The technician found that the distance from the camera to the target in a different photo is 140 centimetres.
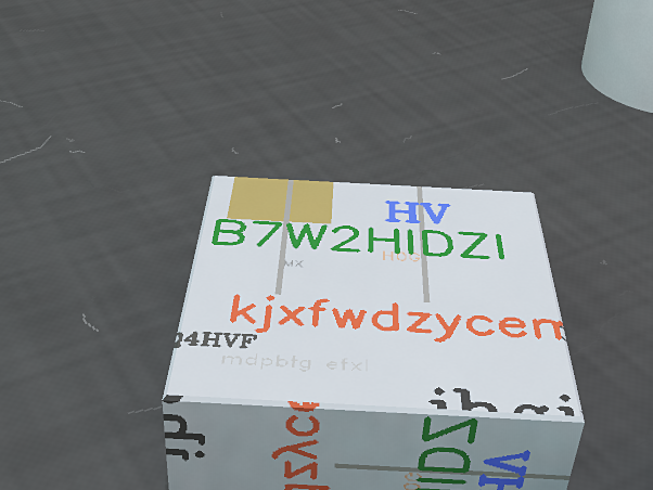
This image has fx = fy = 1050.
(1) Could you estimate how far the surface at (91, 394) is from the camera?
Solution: Approximately 24.1 centimetres.
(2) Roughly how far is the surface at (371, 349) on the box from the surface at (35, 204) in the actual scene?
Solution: Approximately 13.1 centimetres.
